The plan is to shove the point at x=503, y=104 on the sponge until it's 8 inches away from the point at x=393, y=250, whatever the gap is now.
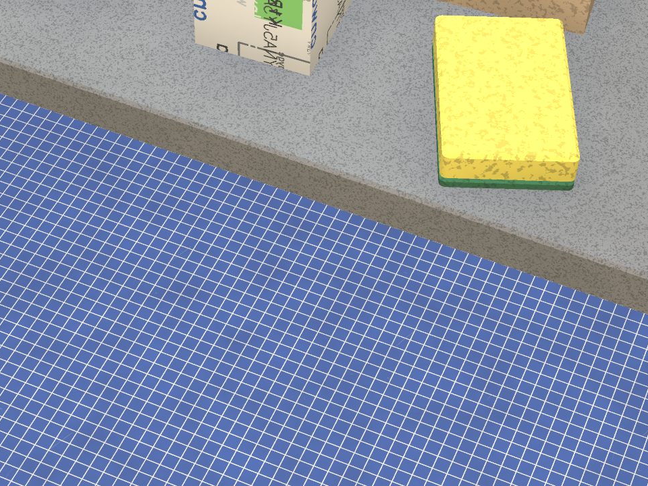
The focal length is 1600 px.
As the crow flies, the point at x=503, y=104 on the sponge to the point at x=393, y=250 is 44.3 inches.
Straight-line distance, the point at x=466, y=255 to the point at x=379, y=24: 42 inches.
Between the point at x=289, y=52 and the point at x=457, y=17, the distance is 3.8 inches.
